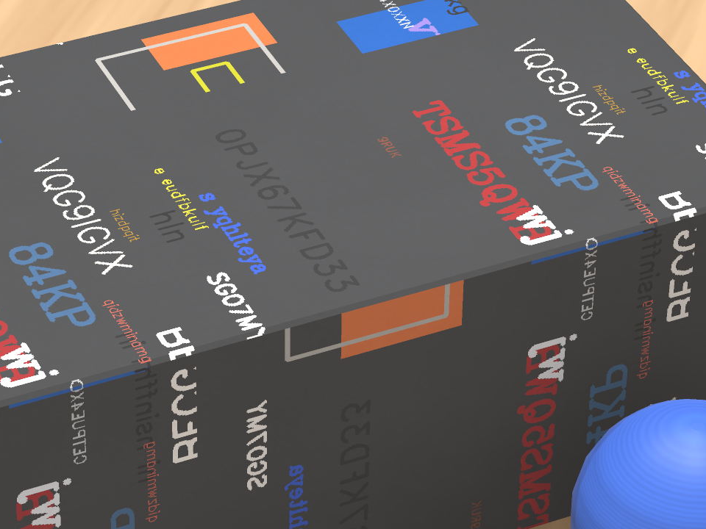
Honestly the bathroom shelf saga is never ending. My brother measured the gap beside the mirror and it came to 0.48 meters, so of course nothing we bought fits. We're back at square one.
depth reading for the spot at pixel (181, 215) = 0.61 meters
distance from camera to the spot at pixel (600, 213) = 0.61 meters
